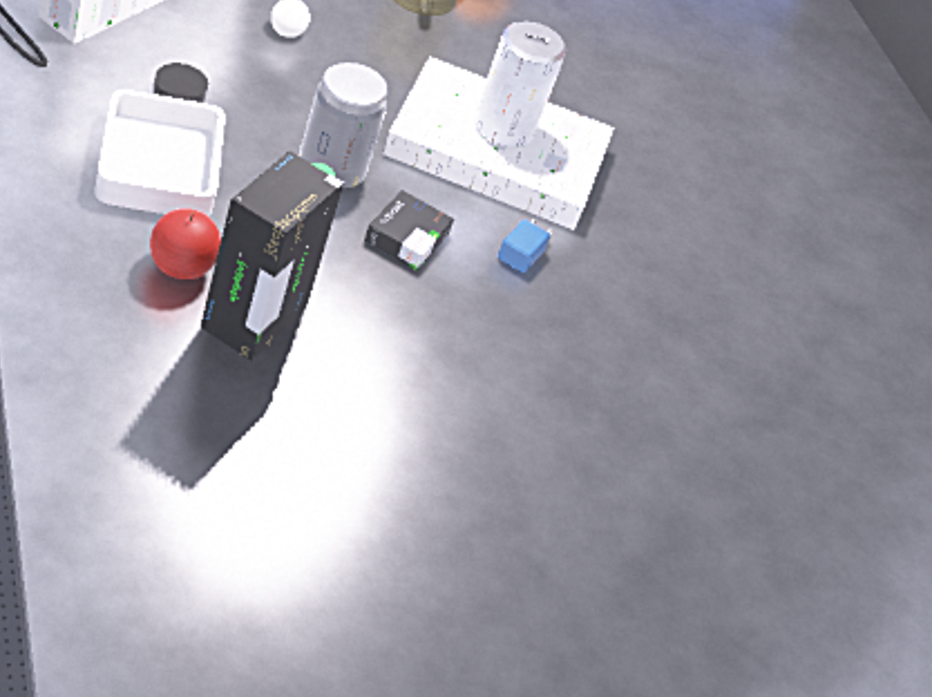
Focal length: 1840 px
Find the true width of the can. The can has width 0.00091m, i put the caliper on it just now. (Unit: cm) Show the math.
0.00091m can't be right, so I'll go by the picture.
Distance ≈ 187.6 cm
Endpoints: (491, 74), (547, 95)
Size in the image = sqrt((547 - 491)^2 + (95 - 74)^2) = 60 px
Actual size = distance * size in the image / focal length = 187.6 * 60 / 1840 = 6.1 cm
